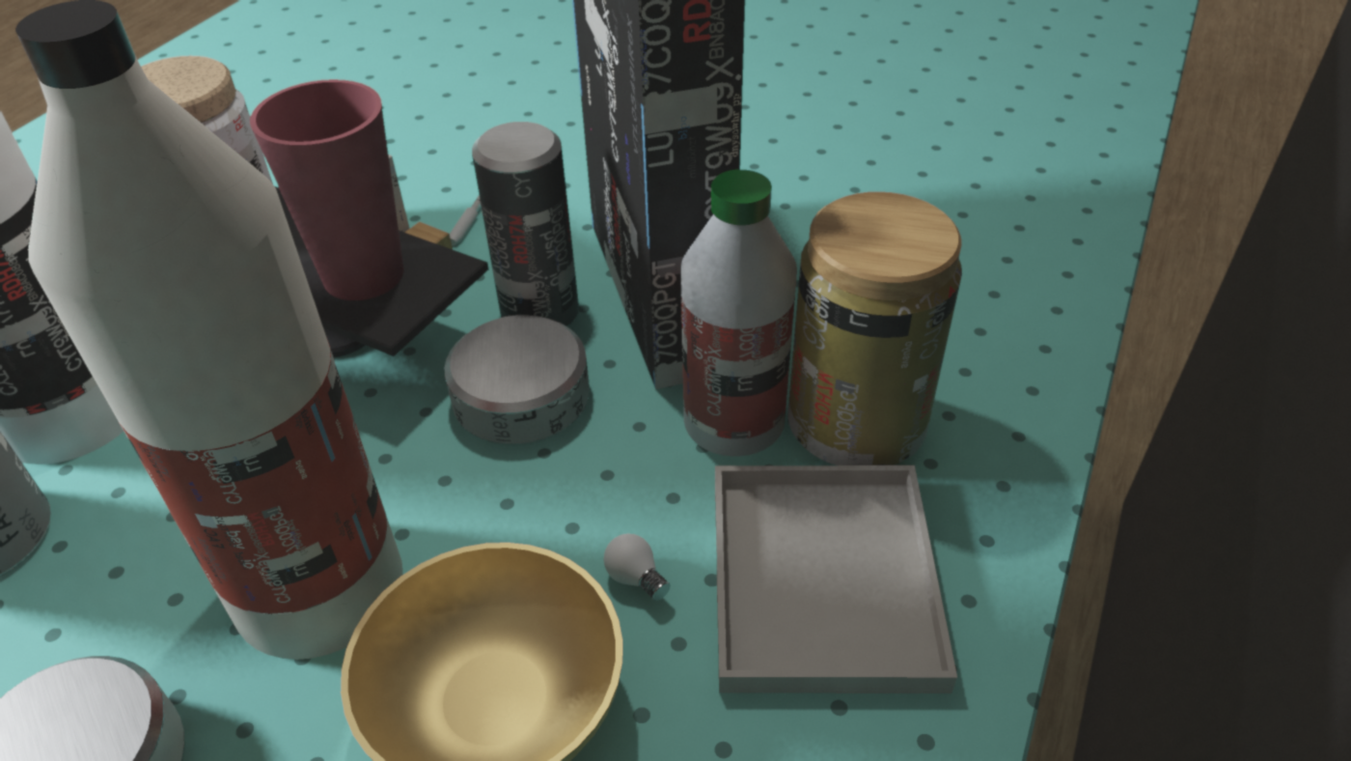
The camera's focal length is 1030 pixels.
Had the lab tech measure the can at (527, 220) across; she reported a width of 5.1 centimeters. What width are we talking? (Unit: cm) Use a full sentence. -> The can at (527, 220) has a width of 5.1 cm.
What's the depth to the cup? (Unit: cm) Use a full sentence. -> In camera coordinates, the cup has a depth of 55.4 cm.
